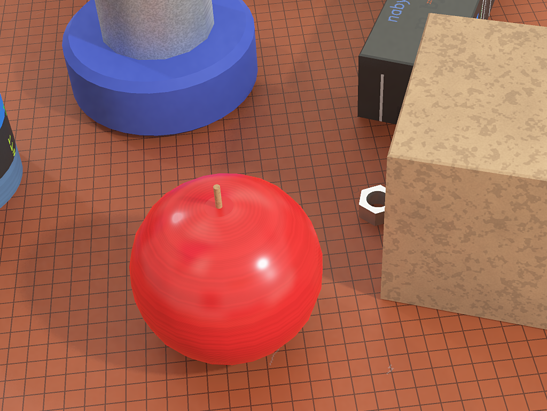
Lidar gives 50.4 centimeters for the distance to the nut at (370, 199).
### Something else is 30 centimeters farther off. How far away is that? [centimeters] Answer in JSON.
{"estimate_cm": 80.4}

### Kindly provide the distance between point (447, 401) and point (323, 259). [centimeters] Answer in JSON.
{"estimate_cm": 9.6}

